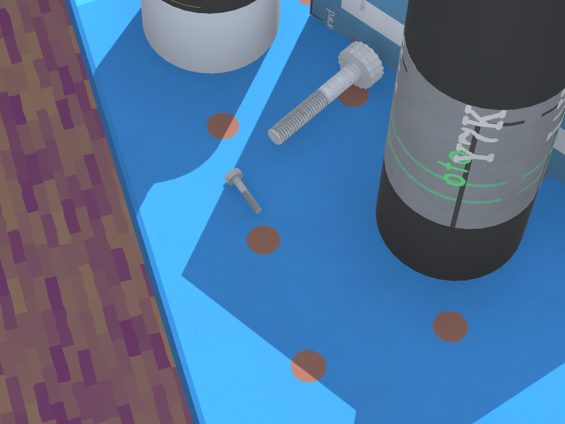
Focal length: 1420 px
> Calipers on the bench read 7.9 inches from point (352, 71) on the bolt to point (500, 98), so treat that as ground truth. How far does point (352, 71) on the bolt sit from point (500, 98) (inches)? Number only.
7.9
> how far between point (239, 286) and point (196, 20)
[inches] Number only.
6
